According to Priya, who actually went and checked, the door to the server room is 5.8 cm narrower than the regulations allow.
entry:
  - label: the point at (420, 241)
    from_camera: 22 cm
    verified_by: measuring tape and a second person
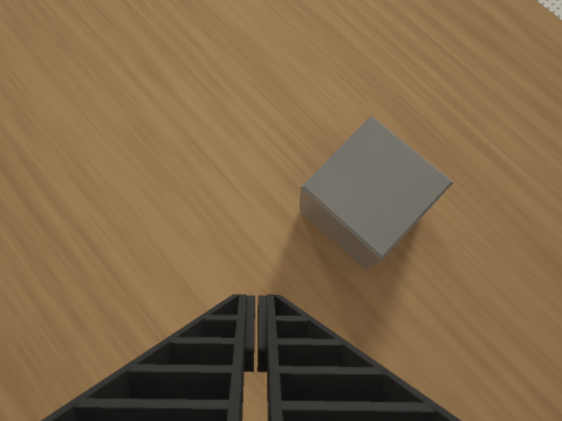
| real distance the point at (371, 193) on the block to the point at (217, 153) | 8.9 cm |
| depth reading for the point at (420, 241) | 22 cm |
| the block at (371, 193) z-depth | 18.2 cm |
